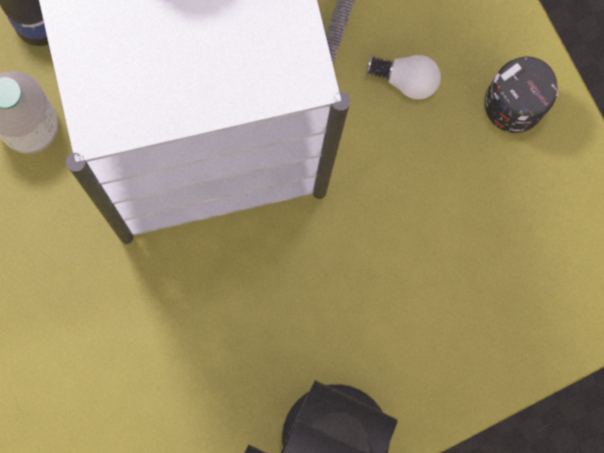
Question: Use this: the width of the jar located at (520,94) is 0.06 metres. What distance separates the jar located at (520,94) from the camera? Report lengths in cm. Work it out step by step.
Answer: True size: about 6.0 cm (from the question)
Opposite edges: (497, 74), (544, 115)
Size in pixels = sqrt((544 - 497)^2 + (115 - 74)^2) = 62 px
Focal length: about 1990 px
Distance = focal length * true size / size in pixels = 1990 * 6.0 / 62 = 192.6 cm
